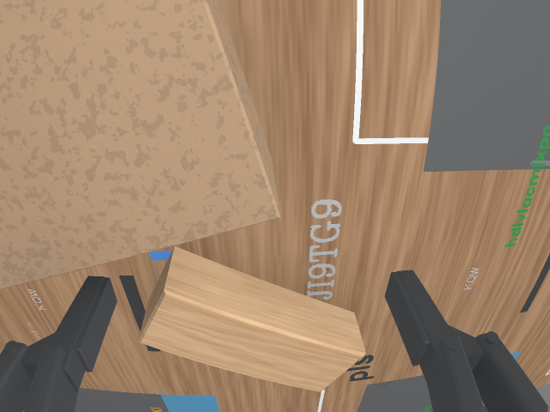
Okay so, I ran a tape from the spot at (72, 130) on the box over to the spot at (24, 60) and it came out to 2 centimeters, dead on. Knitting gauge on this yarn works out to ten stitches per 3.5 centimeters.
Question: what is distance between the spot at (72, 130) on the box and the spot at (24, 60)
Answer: 2 centimeters

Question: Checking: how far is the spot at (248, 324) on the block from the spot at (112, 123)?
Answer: 8.2 centimeters

